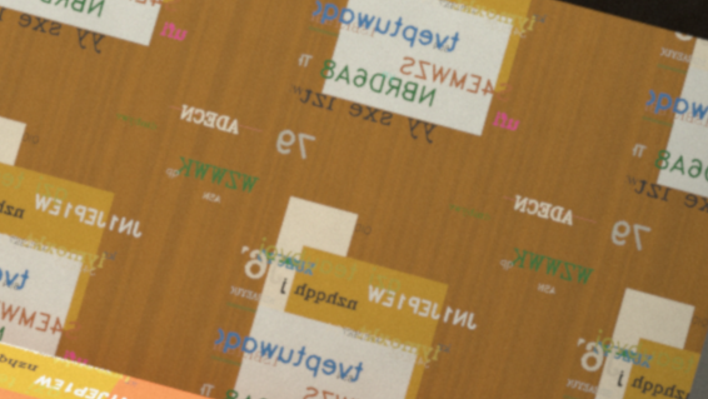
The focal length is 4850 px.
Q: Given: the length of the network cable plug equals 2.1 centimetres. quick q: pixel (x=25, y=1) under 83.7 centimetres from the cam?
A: nope
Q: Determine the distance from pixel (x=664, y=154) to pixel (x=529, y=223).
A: approx. 3.5 centimetres
